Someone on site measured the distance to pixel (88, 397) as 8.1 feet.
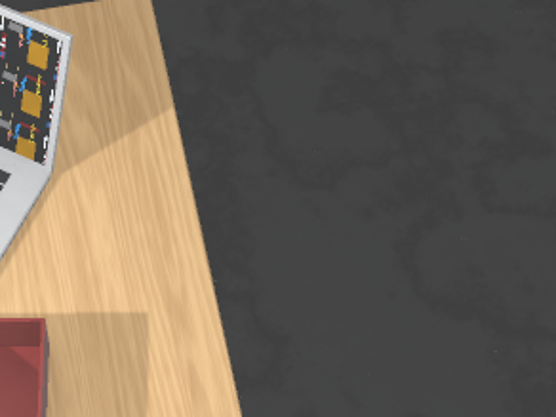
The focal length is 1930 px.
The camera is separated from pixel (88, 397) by 8.1 feet.
